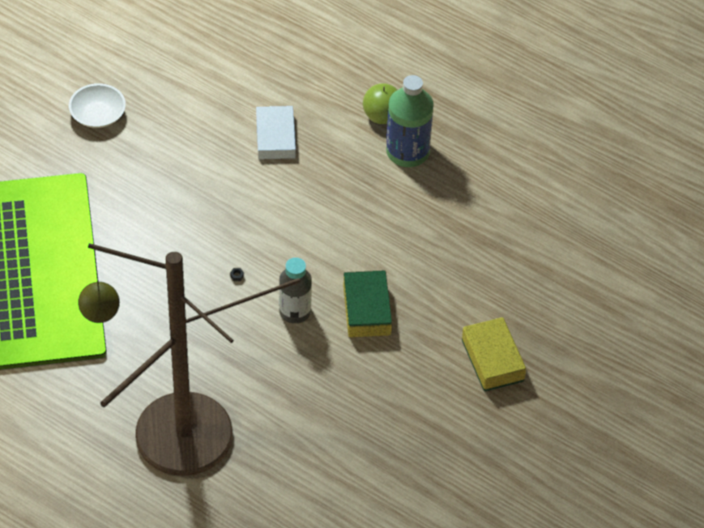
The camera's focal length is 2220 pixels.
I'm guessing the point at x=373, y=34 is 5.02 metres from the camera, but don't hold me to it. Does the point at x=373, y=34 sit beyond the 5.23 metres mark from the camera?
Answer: Nope.
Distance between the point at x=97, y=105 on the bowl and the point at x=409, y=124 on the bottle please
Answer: About 0.52 metres.
